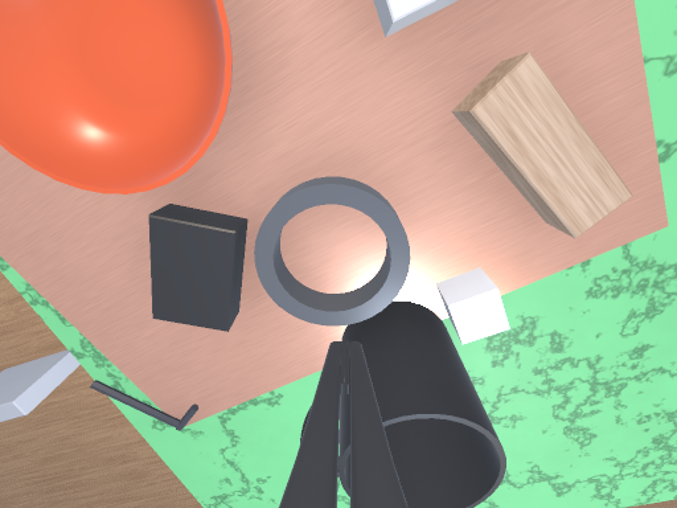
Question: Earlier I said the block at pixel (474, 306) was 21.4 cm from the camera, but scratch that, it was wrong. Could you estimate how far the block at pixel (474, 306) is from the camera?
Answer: It's about 21.1 cm away.

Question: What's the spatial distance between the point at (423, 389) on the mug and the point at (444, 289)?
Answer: approx 8.3 cm

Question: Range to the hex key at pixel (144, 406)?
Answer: Close to 29.1 cm.

